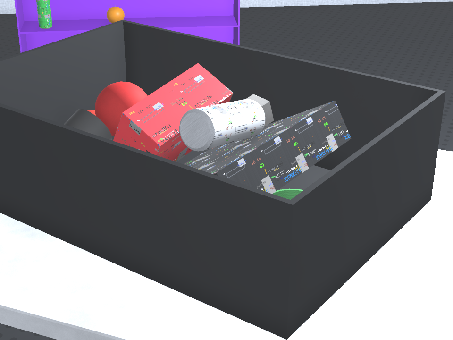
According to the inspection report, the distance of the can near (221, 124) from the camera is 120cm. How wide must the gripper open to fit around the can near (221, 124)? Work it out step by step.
Distance = 120.0 cm (your figure)
Opposite edges: (217, 104), (227, 143)
Size in the image = sqrt((227 - 217)^2 + (143 - 104)^2) = 40 px
Focal length: about 790 px
Actual size = distance * size in the image / focal length = 120.0 * 40 / 790 = 6.1 cm
